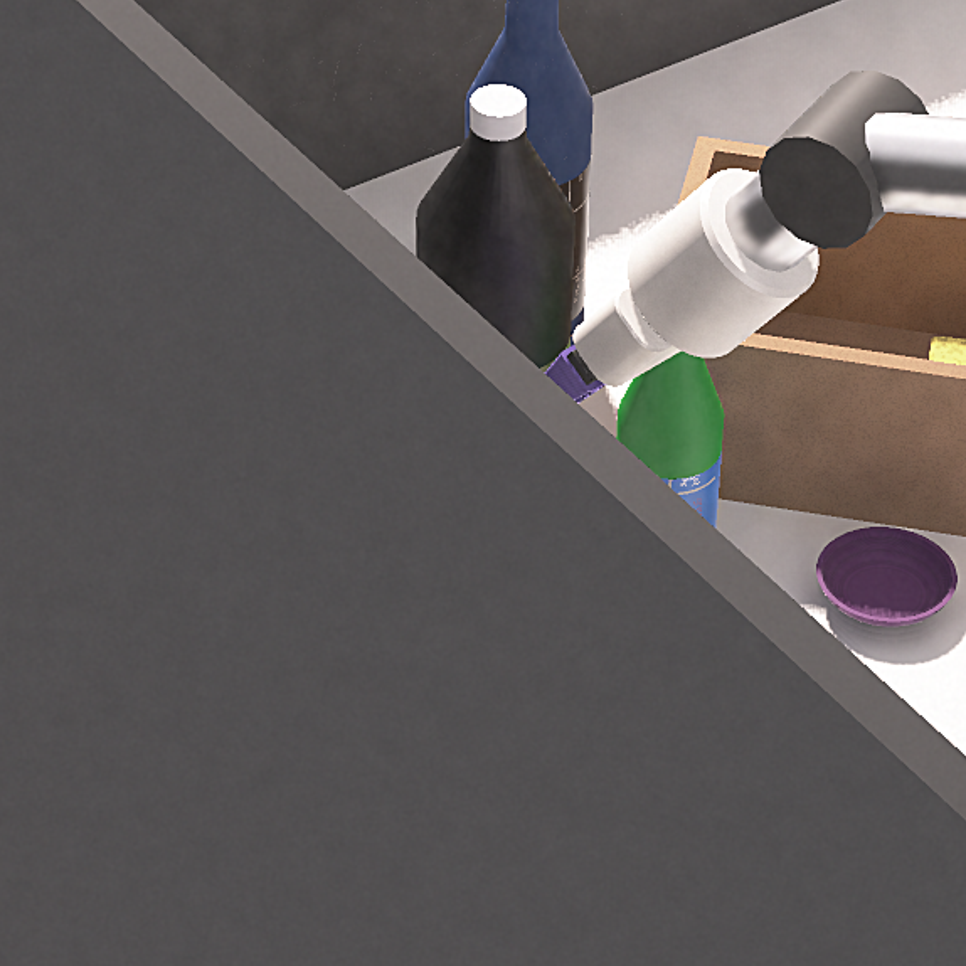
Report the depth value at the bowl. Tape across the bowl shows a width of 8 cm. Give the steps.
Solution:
Physical span = 8.0 cm (from the question)
Opposite edges: (817, 577), (956, 577)
Span in the image = 956 - 817 = 139 px
Focal length ≈ 3720 px
Distance = focal length × physical span / span in the image = 3720 × 8.0 / 139 = 214.1 cm
